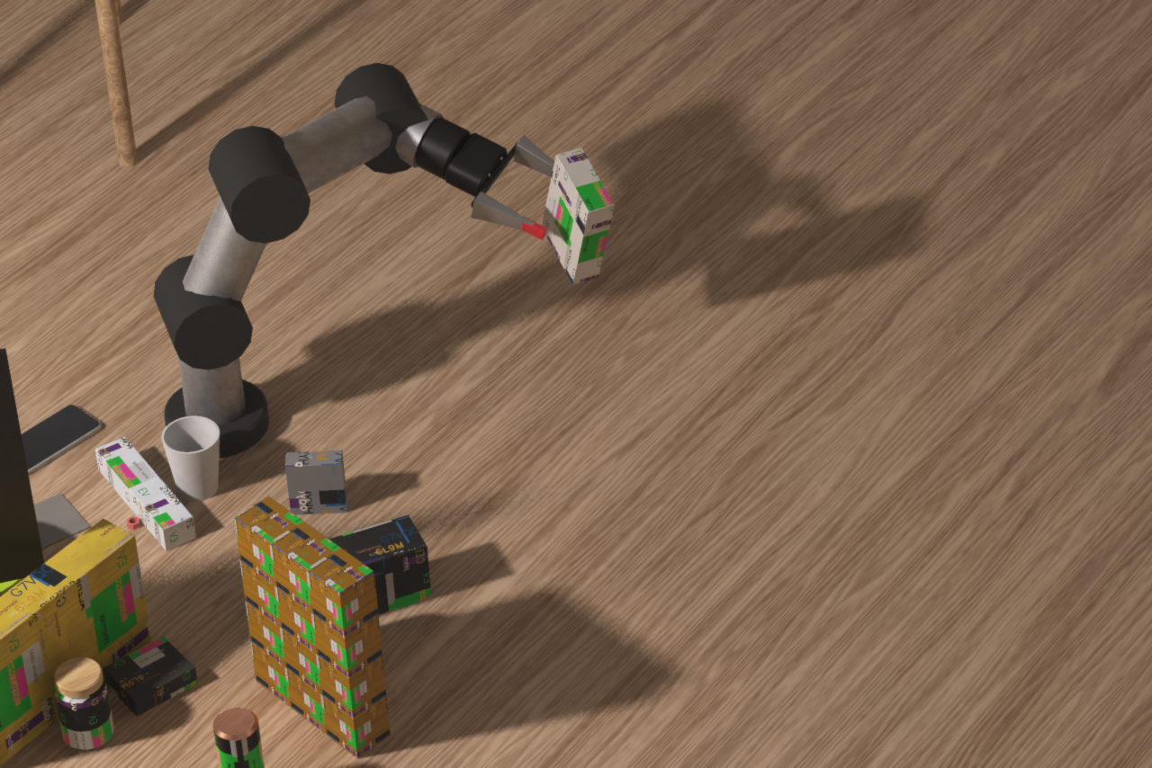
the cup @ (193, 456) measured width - 0.06 meters.
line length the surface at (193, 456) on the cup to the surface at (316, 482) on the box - 0.16 meters.
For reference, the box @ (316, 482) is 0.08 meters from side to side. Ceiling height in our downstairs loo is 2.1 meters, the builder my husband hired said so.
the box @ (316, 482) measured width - 0.08 meters.
